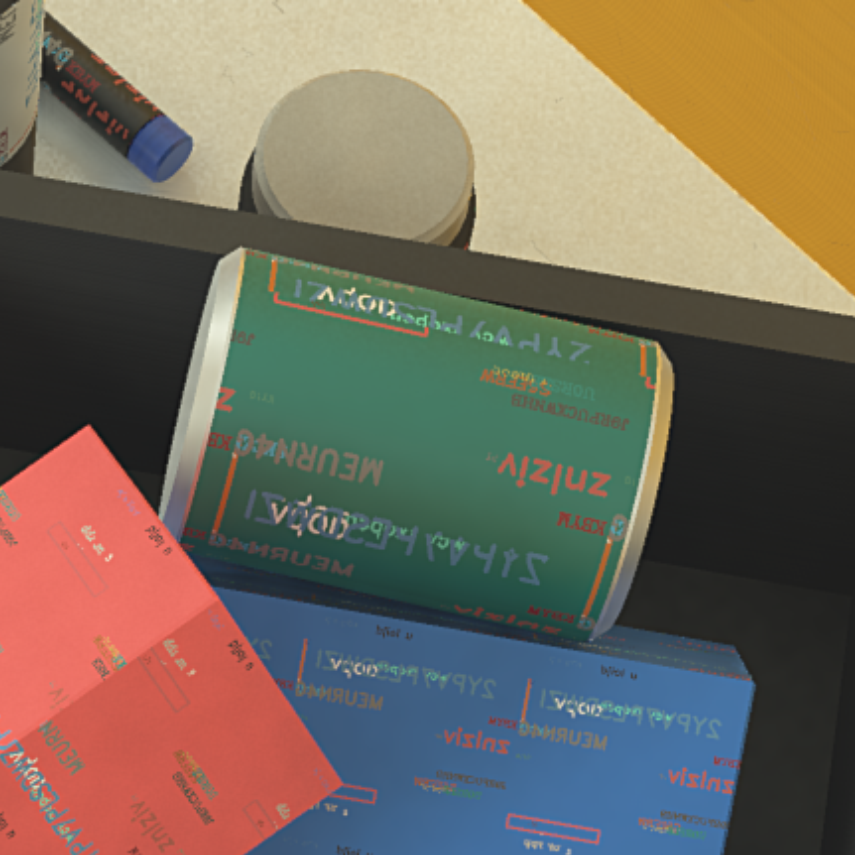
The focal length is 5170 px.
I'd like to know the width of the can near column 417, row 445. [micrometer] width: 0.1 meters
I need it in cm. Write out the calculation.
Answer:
Physical span ≈ 10.0 cm (from the question)
Answer: 10.0 cm
